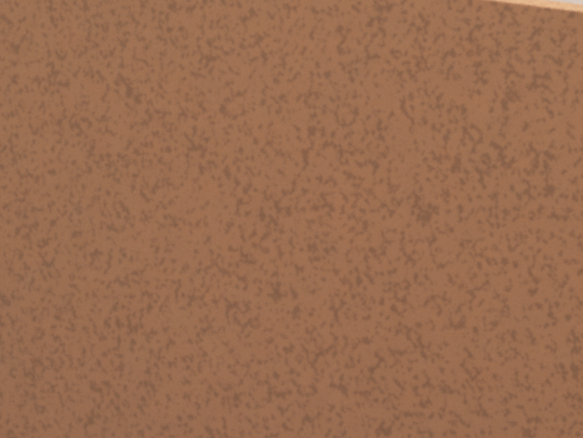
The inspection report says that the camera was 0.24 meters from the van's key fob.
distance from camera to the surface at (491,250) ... 0.293 meters
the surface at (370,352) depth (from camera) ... 0.308 meters
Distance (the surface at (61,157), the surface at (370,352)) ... 0.064 meters
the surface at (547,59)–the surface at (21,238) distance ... 0.103 meters
